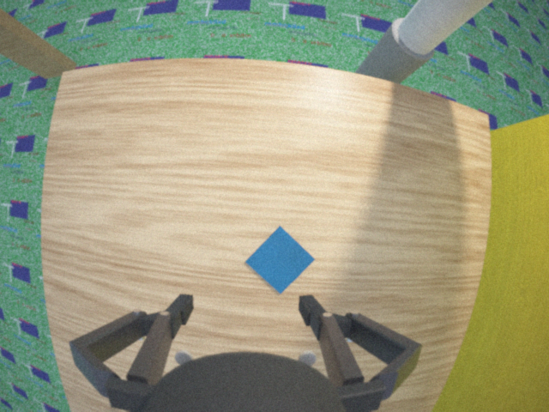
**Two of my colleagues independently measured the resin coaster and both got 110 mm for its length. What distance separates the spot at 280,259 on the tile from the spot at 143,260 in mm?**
198

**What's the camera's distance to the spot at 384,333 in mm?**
103

